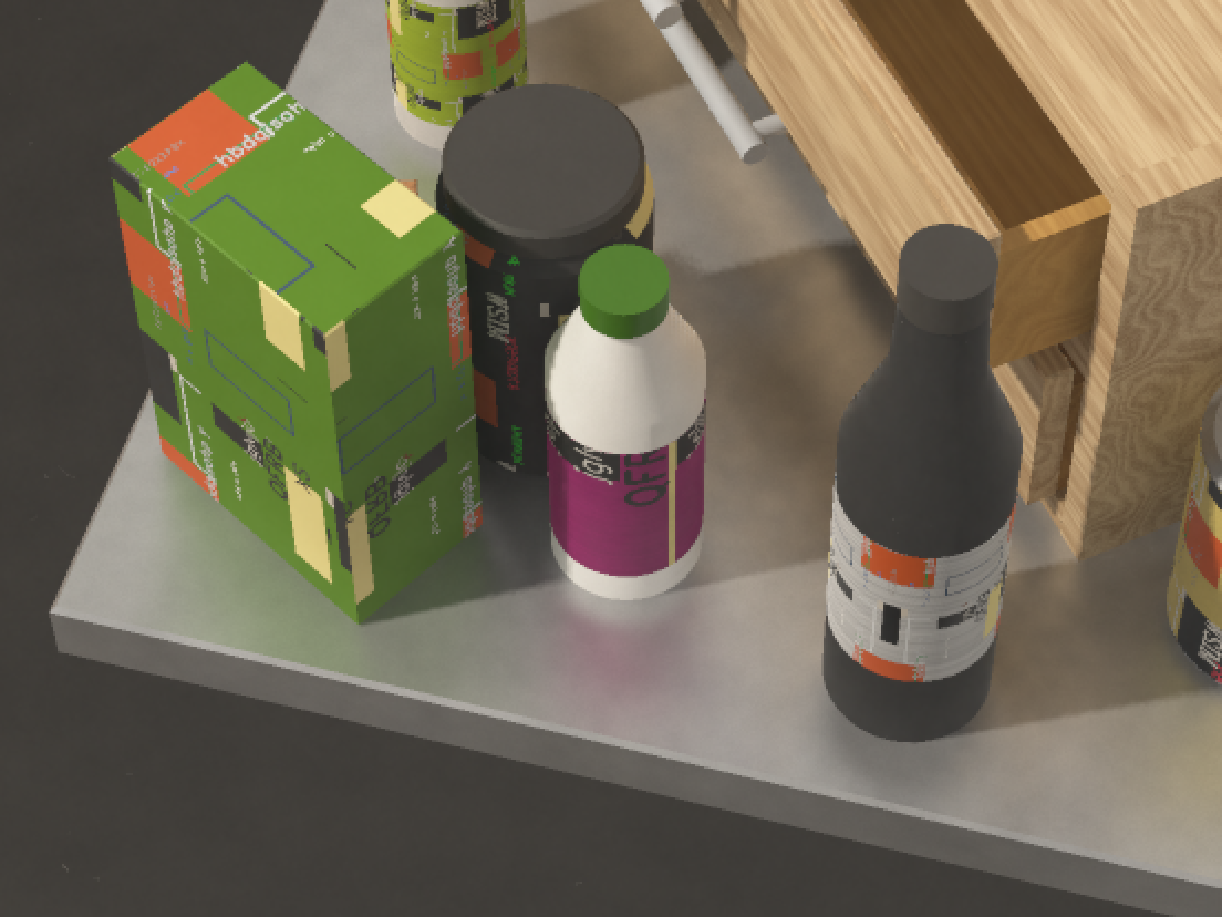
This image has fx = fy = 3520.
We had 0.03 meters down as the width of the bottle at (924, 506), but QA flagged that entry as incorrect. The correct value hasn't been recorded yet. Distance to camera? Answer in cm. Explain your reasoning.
True span ≈ 5.9 cm
Edge pixels: (834, 476), (1018, 489)
Apparent span = √((1018 − 834)² + (489 − 476)²) = 184 px
Distance from the camera = focal length × true span / apparent span = 3520 × 5.9 / 184 = 112.9 cm
